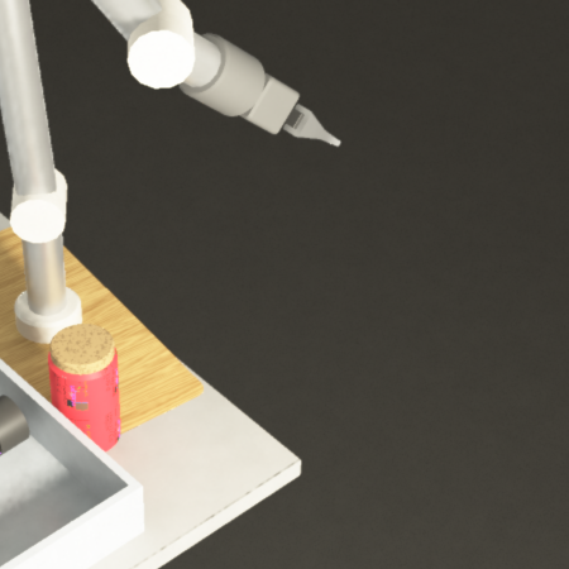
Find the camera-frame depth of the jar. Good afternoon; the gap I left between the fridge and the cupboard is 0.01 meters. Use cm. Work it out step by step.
Real size: about 7.6 cm
Edges: (50, 389), (117, 386)
Apparent size = sqrt((117 - 50)^2 + (389 - 386)^2) = 67 px
Focal length: about 1440 px
Distance = focal length * real size / apparent size = 1440 * 7.6 / 67 = 163.3 cm
